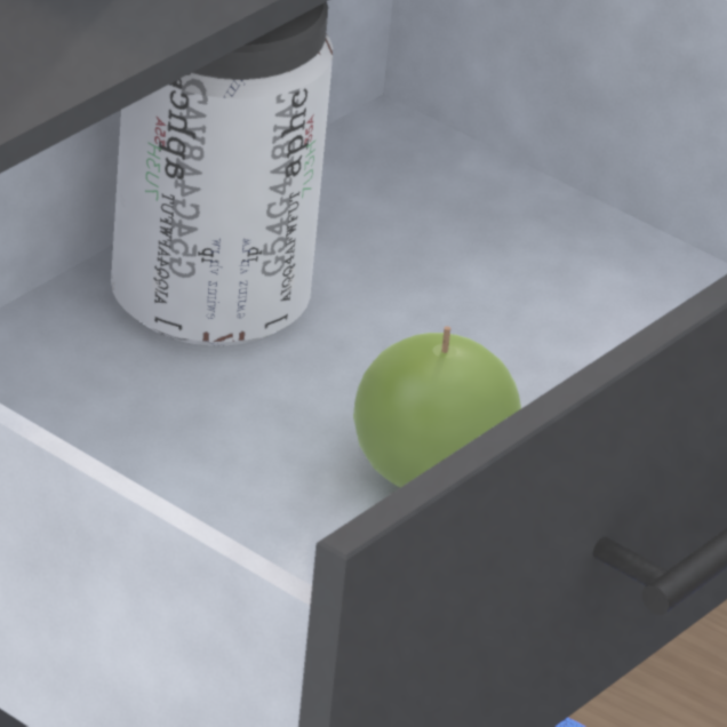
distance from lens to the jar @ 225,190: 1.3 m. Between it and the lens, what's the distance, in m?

1.3 m

